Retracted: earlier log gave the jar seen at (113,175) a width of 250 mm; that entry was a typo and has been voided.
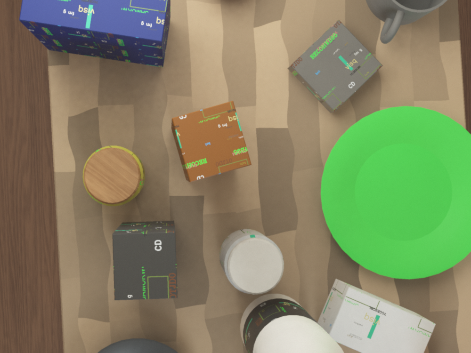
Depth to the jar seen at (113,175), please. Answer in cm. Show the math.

Real size ≈ 7.1 cm
Endpoints: (92, 196), (135, 153)
Apparent size = √((135 − 92)² + (196 − 153)²) = 61 px
Focal length ≈ 810 px
Depth = focal length × real size ÷ apparent size = 810 × 7.1 ÷ 61 = 94.3 cm
